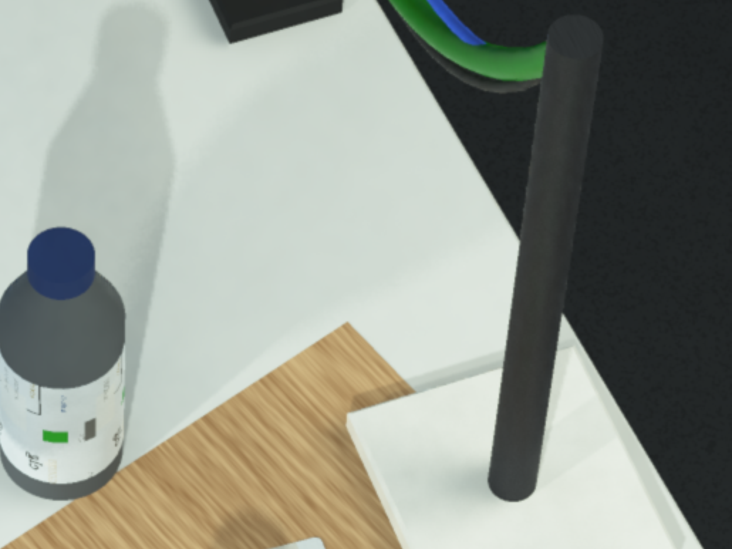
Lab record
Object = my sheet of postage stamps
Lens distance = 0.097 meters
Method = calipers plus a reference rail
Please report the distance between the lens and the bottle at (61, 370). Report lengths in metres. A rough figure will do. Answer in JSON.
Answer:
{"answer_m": 2.1}
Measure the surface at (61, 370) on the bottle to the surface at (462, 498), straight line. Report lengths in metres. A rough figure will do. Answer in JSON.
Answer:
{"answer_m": 0.2}
